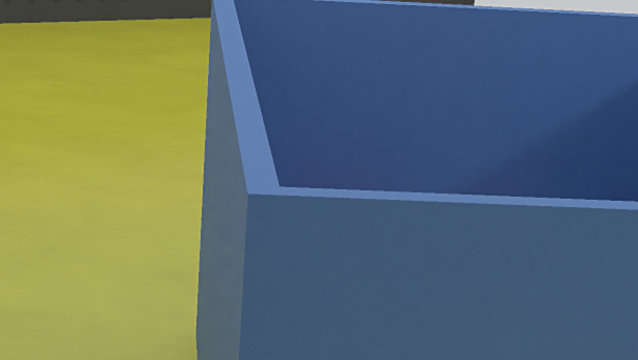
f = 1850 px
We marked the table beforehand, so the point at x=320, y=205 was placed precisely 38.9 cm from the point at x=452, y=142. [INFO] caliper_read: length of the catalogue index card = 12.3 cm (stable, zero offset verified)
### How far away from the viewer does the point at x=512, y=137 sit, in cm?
89.5

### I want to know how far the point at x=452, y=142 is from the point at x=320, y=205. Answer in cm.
38.9

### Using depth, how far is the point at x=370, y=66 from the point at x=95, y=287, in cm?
20.6

